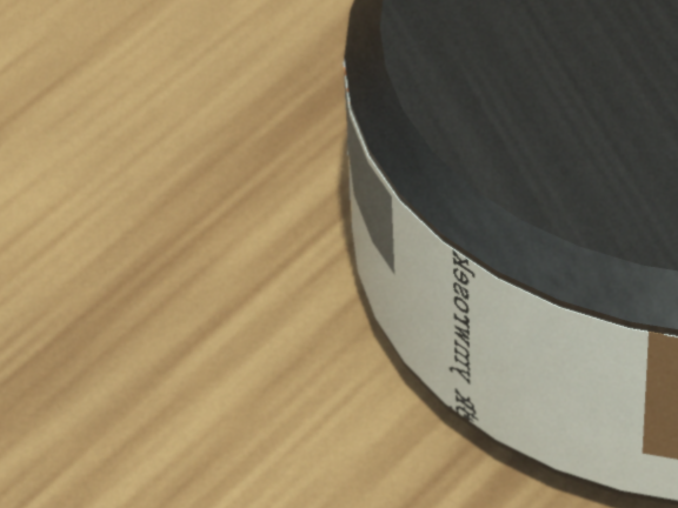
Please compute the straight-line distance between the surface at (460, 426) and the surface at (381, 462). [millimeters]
10 millimetres

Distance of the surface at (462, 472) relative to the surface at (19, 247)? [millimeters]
62 millimetres

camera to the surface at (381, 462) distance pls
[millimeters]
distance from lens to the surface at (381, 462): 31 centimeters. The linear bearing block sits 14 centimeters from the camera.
310 millimetres

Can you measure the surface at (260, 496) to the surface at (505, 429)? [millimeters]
27 millimetres

